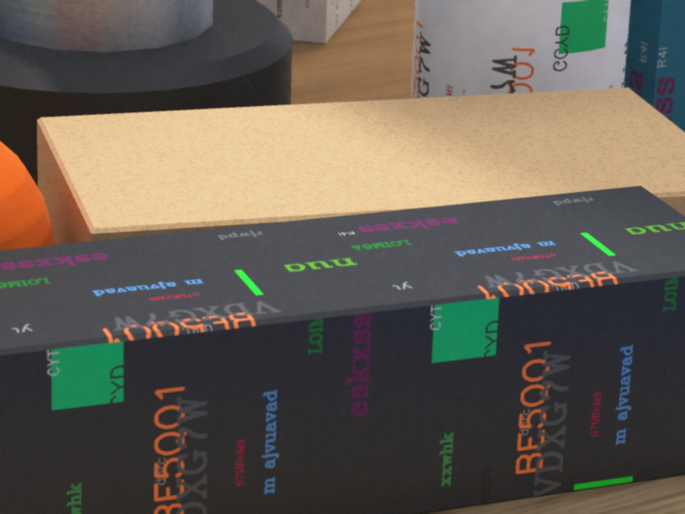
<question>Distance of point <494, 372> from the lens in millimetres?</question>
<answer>427</answer>
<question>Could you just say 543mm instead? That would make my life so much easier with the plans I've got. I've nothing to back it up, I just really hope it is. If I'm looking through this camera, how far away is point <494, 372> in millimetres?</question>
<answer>427</answer>
